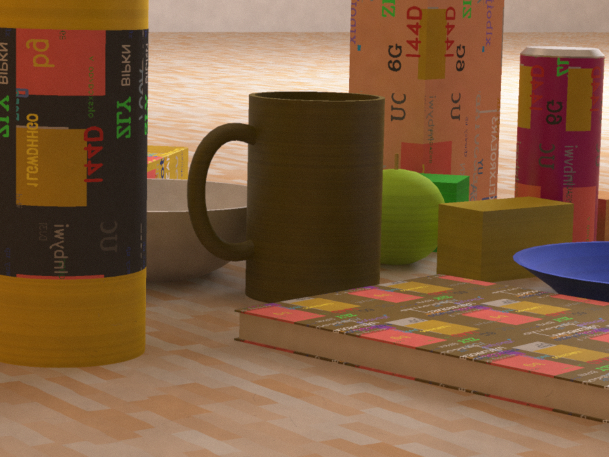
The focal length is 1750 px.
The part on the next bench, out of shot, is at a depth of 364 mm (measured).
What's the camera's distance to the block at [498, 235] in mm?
1025 mm
